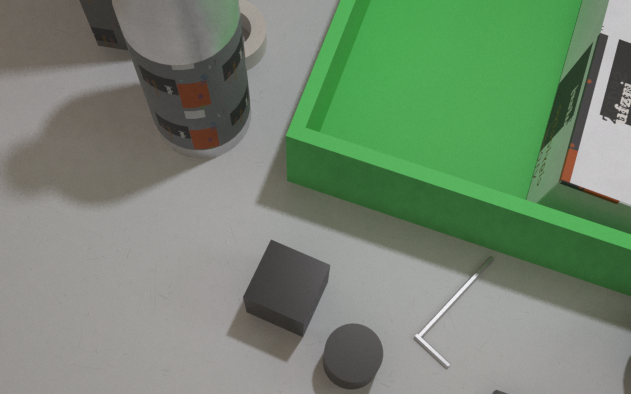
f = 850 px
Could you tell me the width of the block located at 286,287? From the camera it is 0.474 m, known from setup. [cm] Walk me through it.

Depth = 47.4 cm (your figure)
Edge pixels: (254, 273), (318, 301)
Apparent size = sqrt((318 - 254)^2 + (301 - 273)^2) = 70 px
True size = depth * apparent size / focal length = 47.4 * 70 / 850 = 3.9 cm
